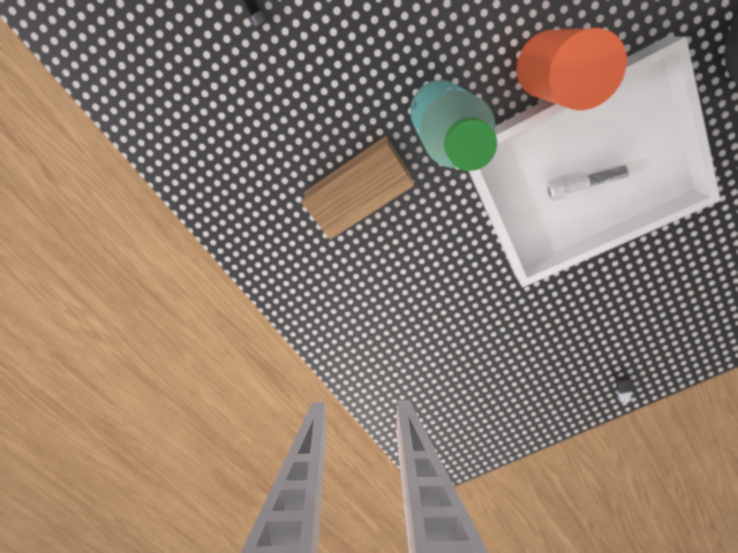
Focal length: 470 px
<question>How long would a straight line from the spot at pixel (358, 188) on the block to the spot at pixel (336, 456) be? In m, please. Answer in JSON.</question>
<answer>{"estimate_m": 1.291}</answer>
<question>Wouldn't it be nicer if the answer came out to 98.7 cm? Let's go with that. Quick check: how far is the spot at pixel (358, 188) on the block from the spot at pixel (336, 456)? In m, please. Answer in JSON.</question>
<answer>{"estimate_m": 1.291}</answer>
